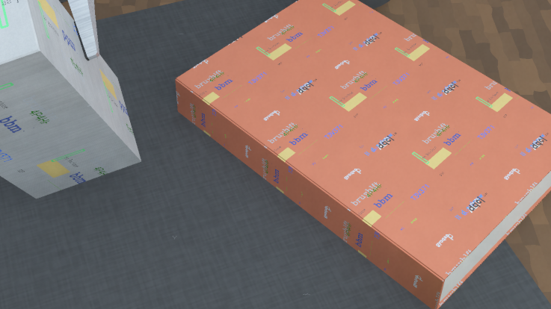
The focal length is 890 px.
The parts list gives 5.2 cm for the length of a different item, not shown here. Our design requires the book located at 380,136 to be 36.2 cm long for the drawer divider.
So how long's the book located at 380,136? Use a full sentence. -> The true length of the book located at 380,136, not its pixel size, is 24.8 cm.
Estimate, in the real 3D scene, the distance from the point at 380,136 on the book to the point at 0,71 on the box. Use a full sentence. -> Taking depth into account, the point at 380,136 on the book and the point at 0,71 on the box are 29.1 cm apart.
